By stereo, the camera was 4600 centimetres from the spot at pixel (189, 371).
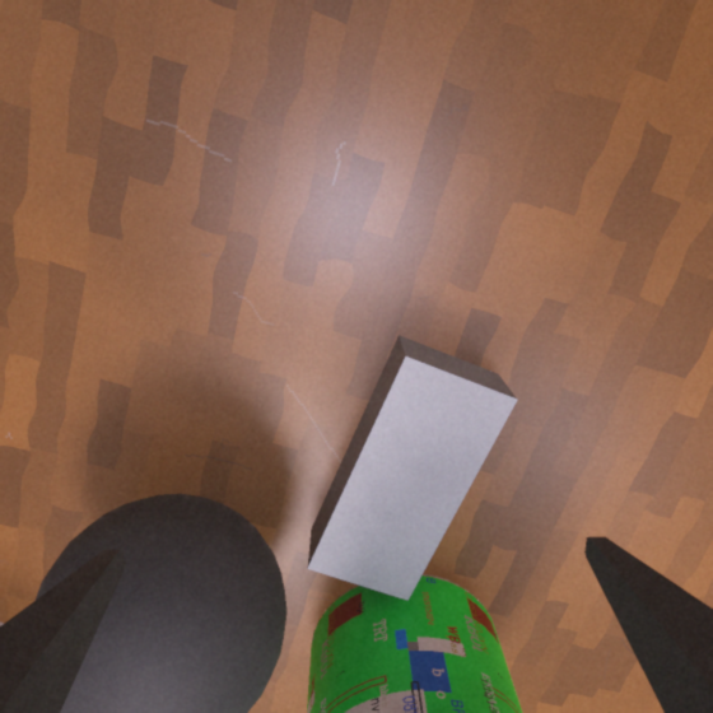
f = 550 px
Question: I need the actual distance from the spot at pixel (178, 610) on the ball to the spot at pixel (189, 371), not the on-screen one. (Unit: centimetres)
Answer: approx 6.7 centimetres

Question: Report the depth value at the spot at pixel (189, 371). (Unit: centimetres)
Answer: 4600 centimetres can't be right. It looks like about 16.4 centimetres.

